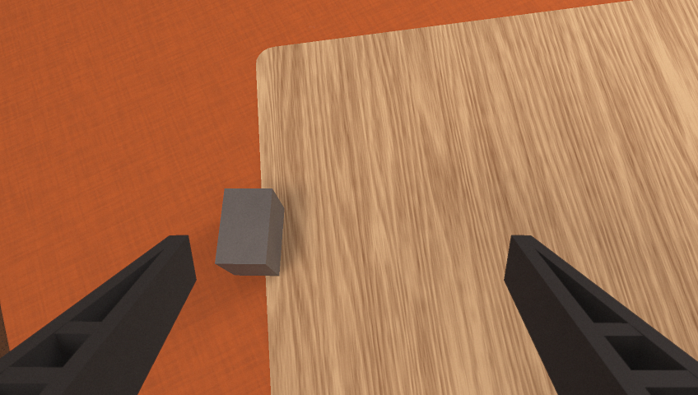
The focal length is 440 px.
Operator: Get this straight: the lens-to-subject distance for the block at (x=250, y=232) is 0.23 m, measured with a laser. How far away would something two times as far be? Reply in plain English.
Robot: It works out to 0.46 m.
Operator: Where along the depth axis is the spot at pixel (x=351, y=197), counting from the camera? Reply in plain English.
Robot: The camera is 0.269 m from the spot at pixel (x=351, y=197).
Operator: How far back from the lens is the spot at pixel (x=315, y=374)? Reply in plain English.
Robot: Depth: 0.236 m.
